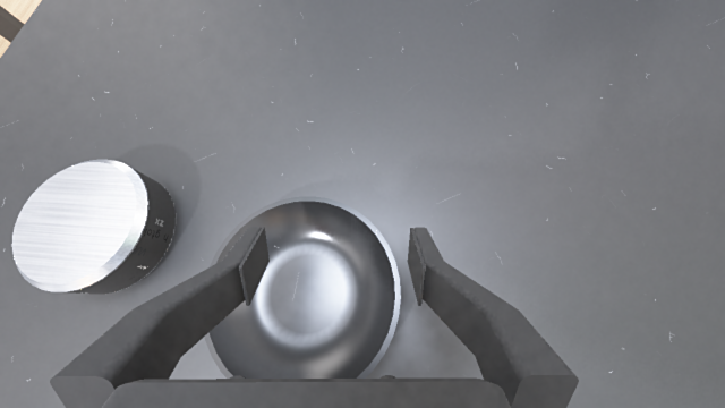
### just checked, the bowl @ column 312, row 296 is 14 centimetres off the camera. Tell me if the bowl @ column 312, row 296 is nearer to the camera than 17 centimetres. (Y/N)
Y

